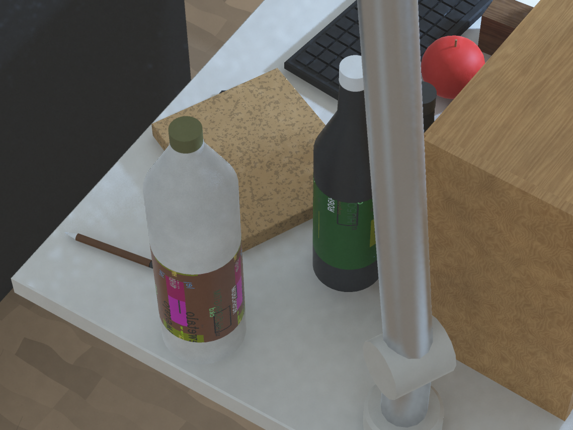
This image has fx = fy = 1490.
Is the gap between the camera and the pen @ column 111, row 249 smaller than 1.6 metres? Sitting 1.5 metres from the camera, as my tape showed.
Yep.
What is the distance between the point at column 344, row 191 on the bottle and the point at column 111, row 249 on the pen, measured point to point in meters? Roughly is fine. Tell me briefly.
Straight line: 0.3 metres.
